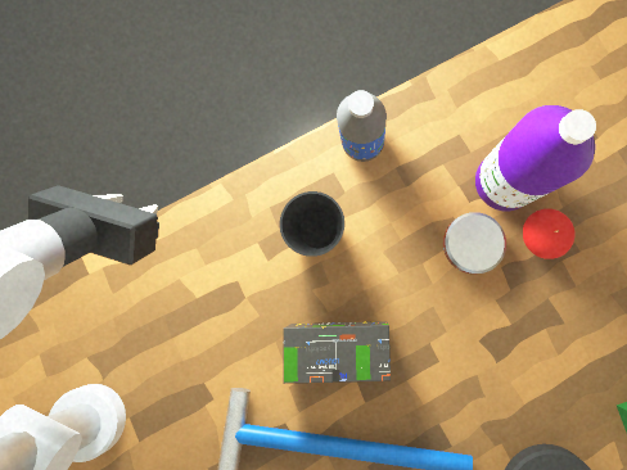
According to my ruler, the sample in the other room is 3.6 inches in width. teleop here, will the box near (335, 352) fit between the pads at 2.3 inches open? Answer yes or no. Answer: no
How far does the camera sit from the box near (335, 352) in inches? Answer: approx. 28.8 inches
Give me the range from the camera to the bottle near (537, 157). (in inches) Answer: approx. 23.5 inches
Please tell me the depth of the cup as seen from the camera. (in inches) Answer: approx. 33 inches
